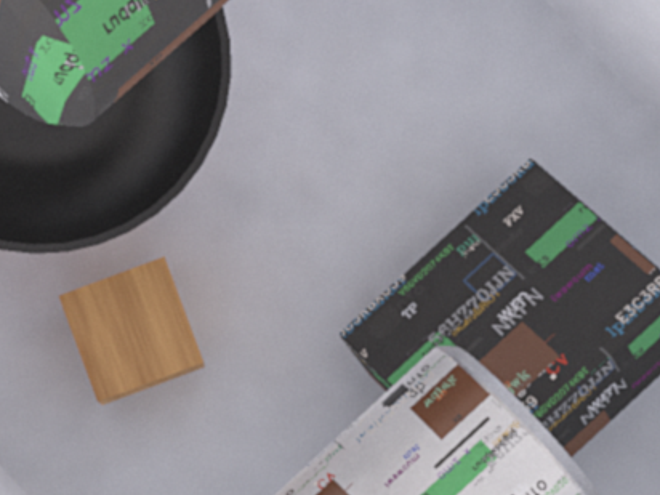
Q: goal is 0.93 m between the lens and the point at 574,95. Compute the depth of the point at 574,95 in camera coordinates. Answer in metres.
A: The depth is 0.961 m.
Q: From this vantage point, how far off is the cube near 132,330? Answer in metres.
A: It's 0.91 m away.
